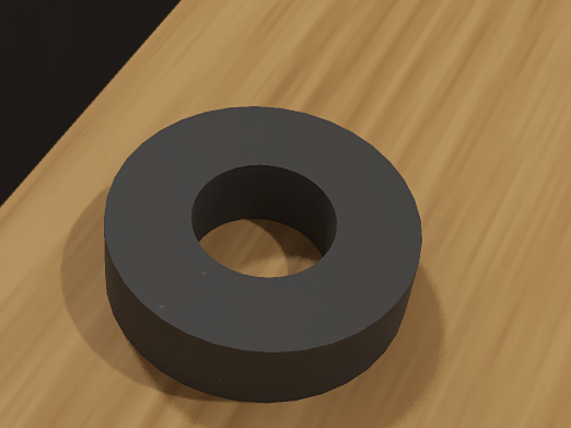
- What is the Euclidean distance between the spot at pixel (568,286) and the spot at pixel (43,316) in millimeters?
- 121 mm
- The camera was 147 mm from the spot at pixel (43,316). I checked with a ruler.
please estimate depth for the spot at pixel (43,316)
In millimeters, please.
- 147 mm
